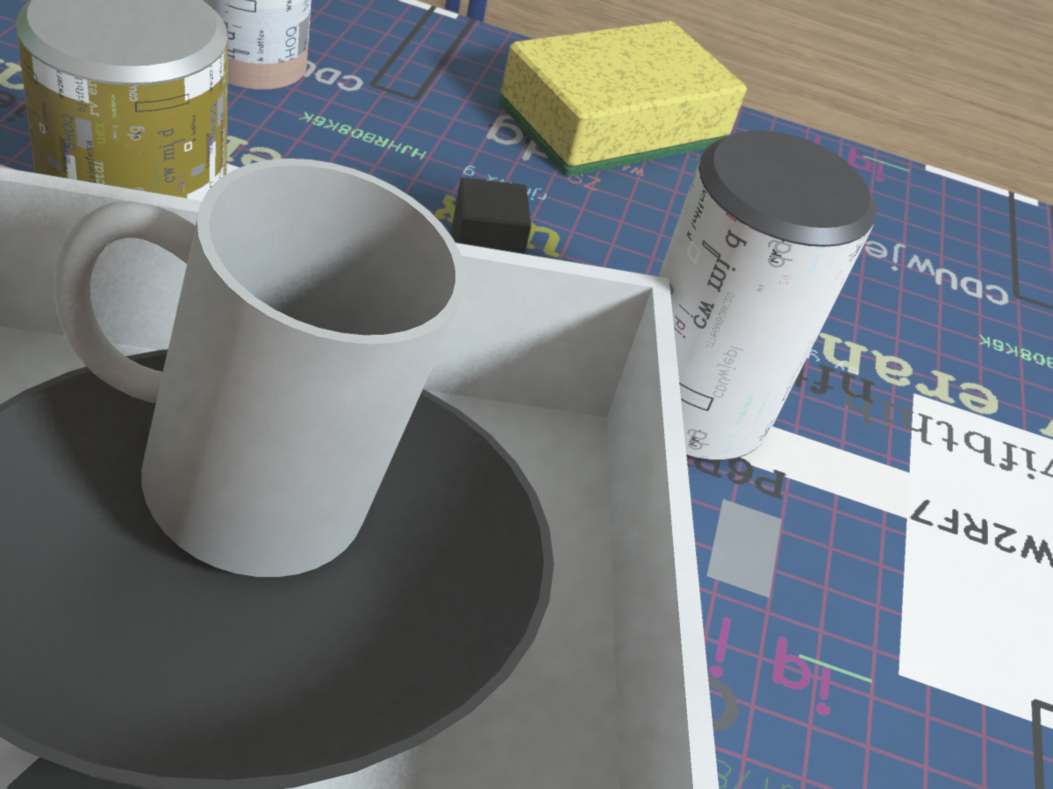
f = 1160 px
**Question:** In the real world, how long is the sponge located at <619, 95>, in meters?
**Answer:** 0.128 m

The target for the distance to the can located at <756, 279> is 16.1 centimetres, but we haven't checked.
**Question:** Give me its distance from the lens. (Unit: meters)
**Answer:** 0.409 m

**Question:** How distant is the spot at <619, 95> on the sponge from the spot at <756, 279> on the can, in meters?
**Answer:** 0.222 m

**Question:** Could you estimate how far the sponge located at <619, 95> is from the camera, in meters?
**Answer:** 0.598 m

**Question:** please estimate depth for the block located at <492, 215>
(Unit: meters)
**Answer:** 0.519 m

